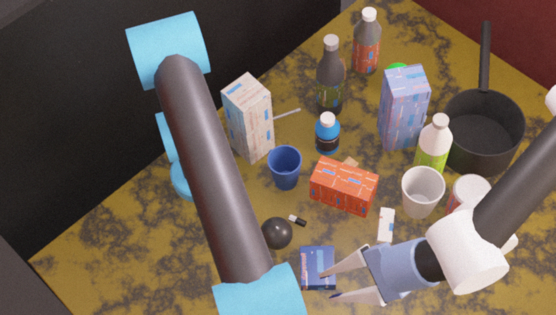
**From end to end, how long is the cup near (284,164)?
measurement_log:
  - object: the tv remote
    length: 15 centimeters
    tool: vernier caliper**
around 10 centimeters

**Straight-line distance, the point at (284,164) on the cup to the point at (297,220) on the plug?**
around 13 centimeters

